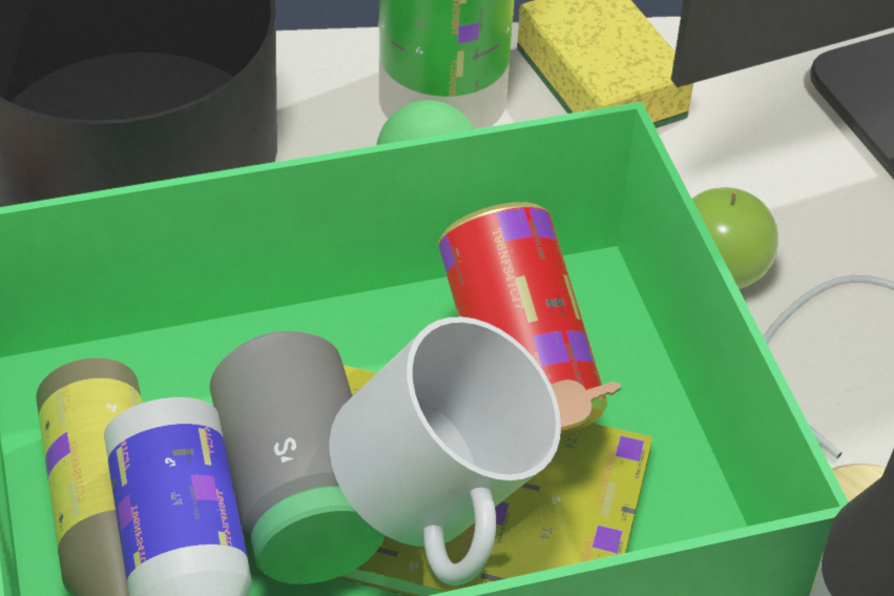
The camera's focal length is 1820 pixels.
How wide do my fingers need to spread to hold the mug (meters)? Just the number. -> 0.117
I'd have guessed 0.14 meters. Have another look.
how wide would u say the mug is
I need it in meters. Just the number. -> 0.117
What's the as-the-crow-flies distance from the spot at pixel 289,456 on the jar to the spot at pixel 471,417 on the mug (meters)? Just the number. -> 0.102
